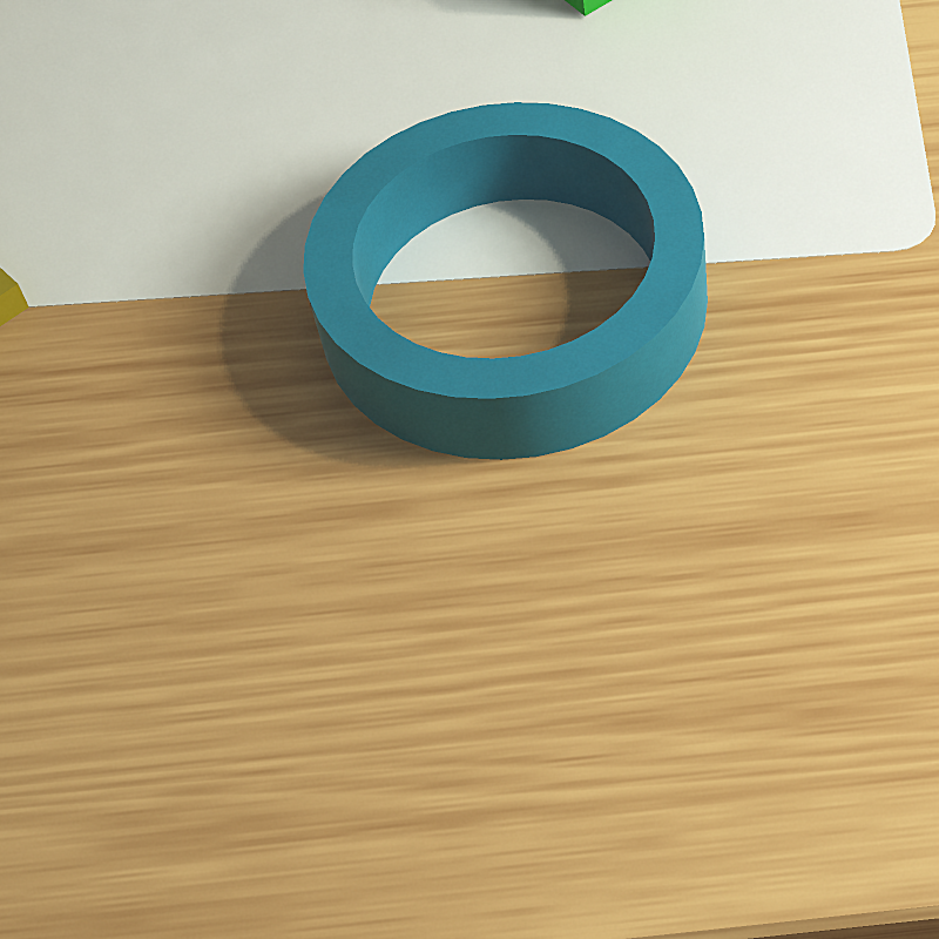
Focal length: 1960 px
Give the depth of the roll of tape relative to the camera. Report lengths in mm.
463
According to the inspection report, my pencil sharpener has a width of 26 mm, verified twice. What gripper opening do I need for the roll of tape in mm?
98
